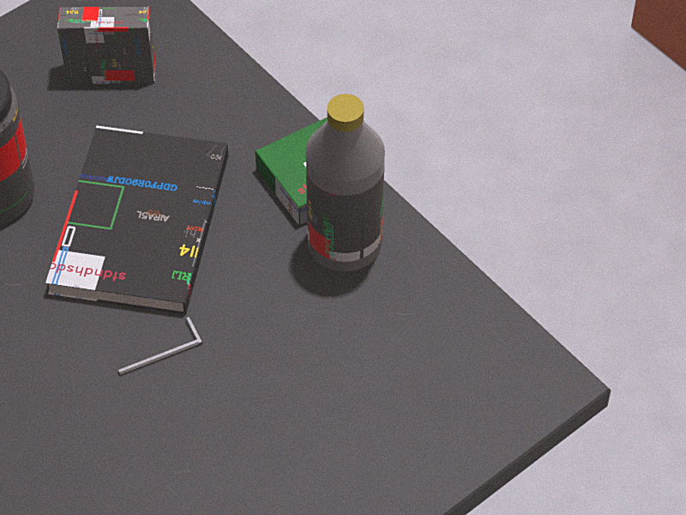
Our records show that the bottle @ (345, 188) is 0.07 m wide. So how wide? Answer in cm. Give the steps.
True span = 7.0 cm (given)
Answer: 7.0 cm
